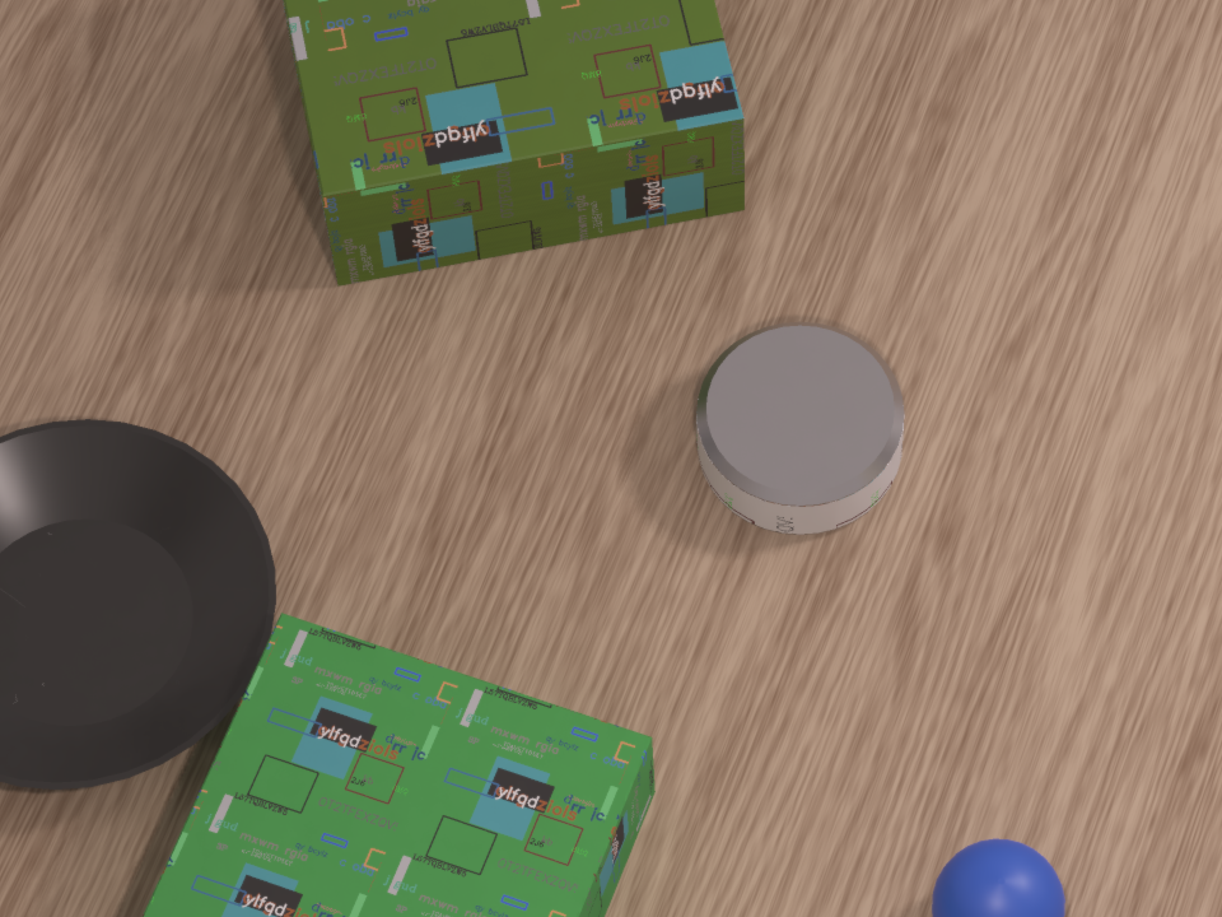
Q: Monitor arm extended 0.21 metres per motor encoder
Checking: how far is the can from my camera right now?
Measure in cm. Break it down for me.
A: True span ≈ 8.4 cm
Opposite edges: (696, 428), (903, 428)
Span in pixels = 903 - 696 = 207 px
Focal length ≈ 4340 px
Depth = focal length × true span / span in pixels = 4340 × 8.4 / 207 = 176.1 cm
